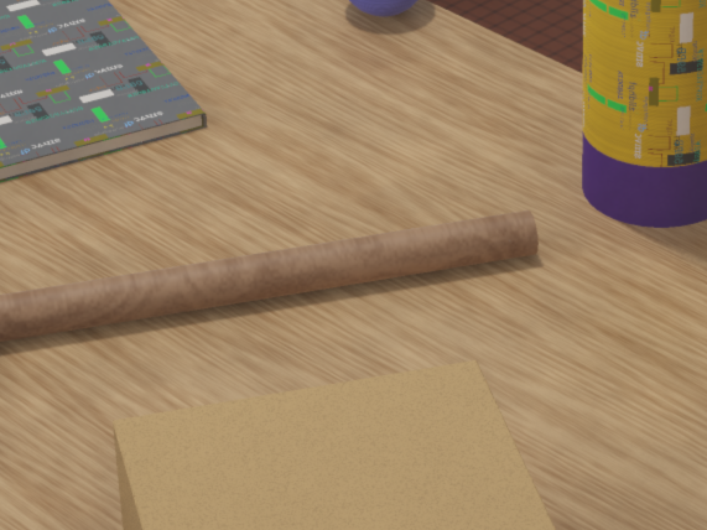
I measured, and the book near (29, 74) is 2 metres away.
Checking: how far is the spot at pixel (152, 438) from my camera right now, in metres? 1.5
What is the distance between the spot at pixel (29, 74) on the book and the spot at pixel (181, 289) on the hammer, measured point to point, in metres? 0.3
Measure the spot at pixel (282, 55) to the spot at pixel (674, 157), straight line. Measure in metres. 0.3
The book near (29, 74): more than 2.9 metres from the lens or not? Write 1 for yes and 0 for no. 0
